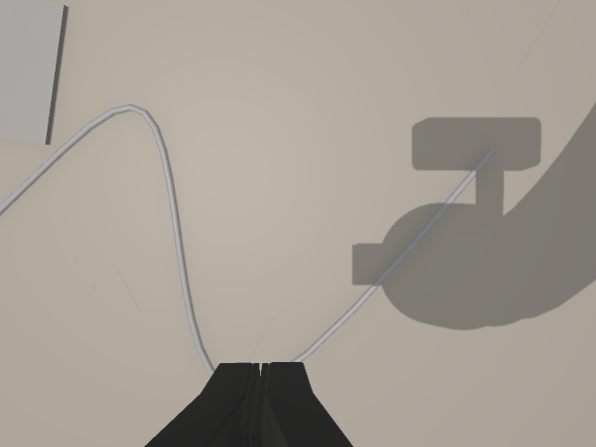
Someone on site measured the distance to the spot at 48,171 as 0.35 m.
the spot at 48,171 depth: 0.35 m.
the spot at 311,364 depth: 0.36 m.
